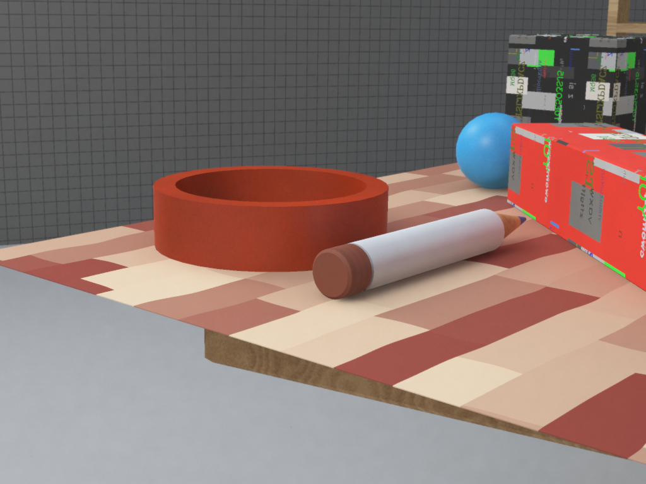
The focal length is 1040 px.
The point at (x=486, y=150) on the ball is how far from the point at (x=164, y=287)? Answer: 0.23 m
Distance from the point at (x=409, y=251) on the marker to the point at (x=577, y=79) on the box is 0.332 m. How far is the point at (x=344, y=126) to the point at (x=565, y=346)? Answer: 3.245 m
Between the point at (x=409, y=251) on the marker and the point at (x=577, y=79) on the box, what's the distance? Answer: 0.332 m
